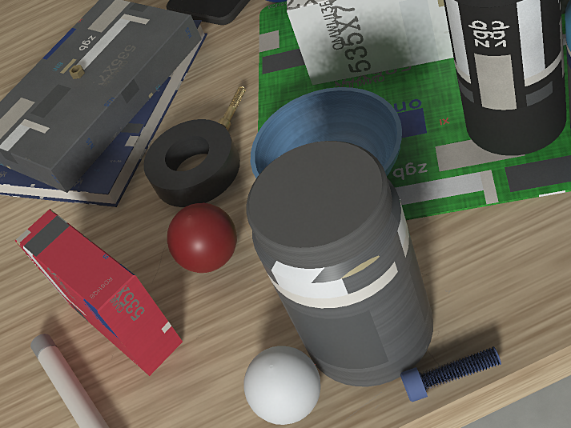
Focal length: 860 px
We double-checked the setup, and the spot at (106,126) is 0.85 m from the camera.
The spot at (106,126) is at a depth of 0.85 m.
